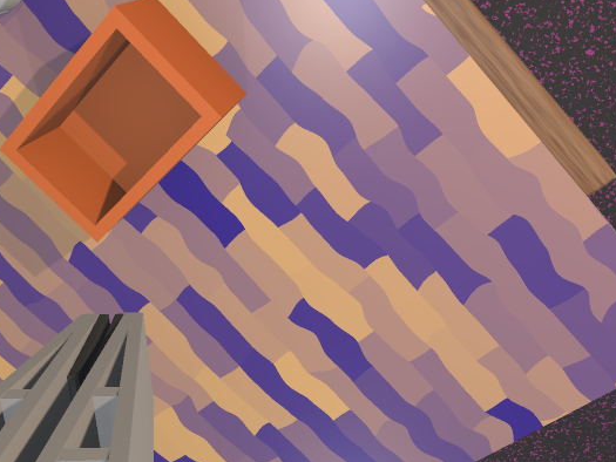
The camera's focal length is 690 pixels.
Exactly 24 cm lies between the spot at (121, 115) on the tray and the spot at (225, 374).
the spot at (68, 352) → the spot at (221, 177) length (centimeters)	40.5
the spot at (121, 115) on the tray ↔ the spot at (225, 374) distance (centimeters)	24
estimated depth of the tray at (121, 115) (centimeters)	51.3
